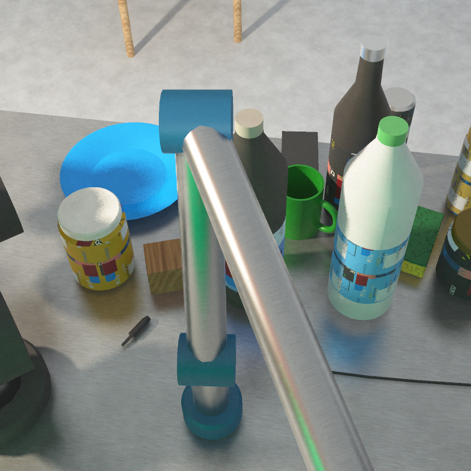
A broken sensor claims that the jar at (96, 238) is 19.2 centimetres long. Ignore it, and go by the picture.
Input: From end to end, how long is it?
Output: 14.4 centimetres.
